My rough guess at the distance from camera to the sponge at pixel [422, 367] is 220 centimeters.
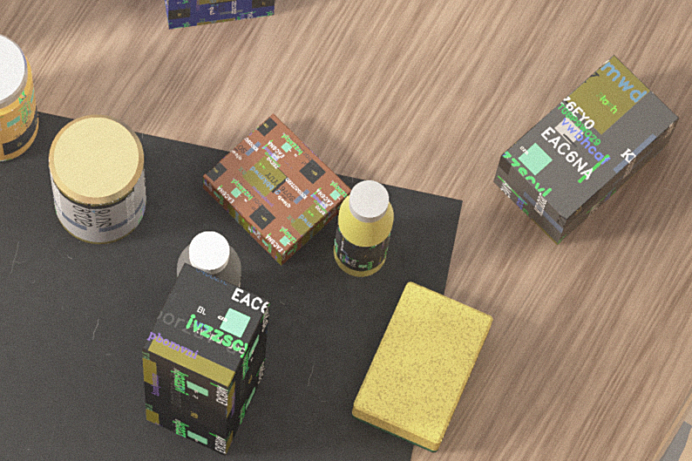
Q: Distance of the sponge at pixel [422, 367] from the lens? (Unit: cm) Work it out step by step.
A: Actual span ≈ 11.8 cm
Opposite edges: (392, 435), (450, 299)
Span in the image = √((450 - 392)² + (435 - 299)²) = 148 px
Focal length ≈ 2930 px
Distance = focal length × actual span / span in the image = 2930 × 11.8 / 148 = 233.6 cm
